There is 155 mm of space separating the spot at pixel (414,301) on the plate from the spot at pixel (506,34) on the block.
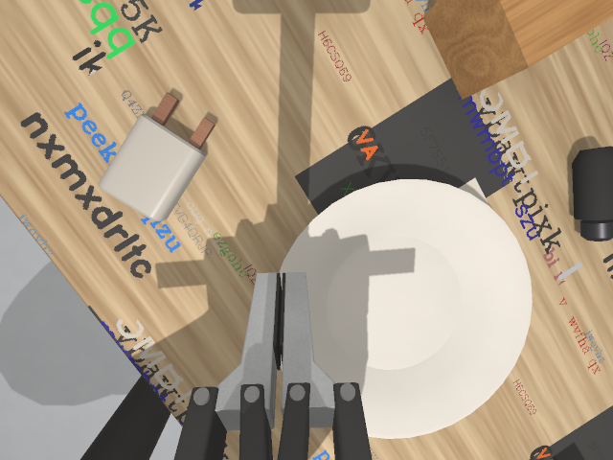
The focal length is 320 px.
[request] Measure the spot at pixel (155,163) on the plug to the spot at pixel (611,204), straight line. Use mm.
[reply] Around 272 mm
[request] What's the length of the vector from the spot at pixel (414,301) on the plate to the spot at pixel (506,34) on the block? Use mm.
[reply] 155 mm
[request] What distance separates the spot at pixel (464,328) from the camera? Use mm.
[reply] Around 218 mm
